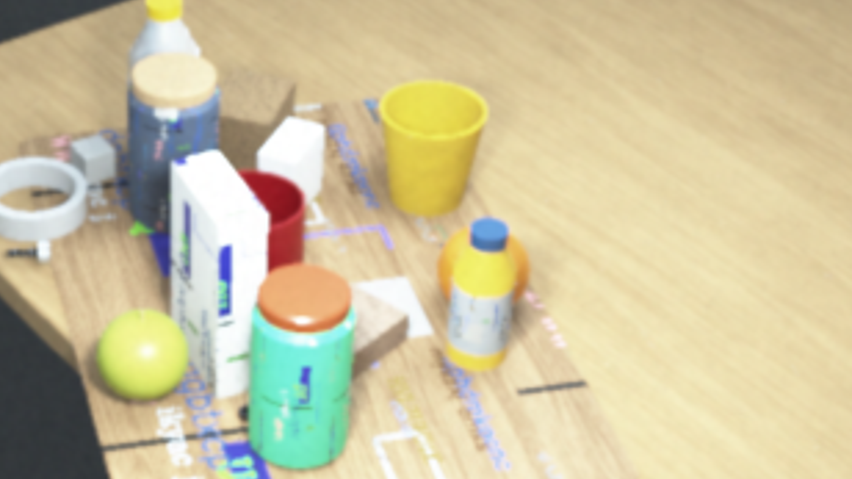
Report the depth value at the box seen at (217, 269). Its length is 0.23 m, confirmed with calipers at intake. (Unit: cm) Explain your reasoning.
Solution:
Actual size: about 23.0 cm (from the question)
Edge pixels: (218, 156), (218, 397)
Size in pixels = 397 - 156 = 241 px
Focal length: about 2190 px
Distance from the camera = focal length * actual size / size in pixels = 2190 * 23.0 / 241 = 209.0 cm
